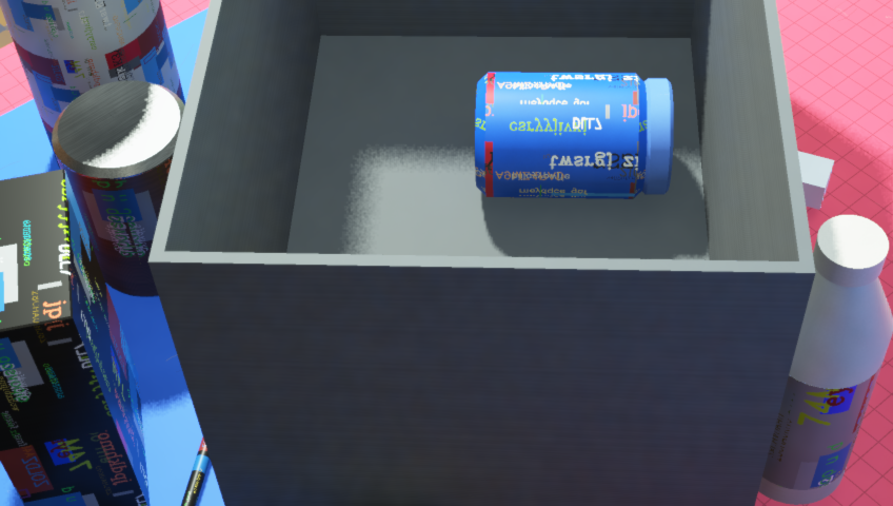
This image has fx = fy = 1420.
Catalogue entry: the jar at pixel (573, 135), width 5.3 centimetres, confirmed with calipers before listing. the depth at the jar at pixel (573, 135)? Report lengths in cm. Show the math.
True span = 5.3 cm (as stated)
Edge pixels: (573, 197), (574, 73)
Apparent span = sqrt((574 - 573)**2 + (197 - 73)**2) = 124 px
Depth = focal length * true span / apparent span = 1420 * 5.3 / 124 = 60.7 cm
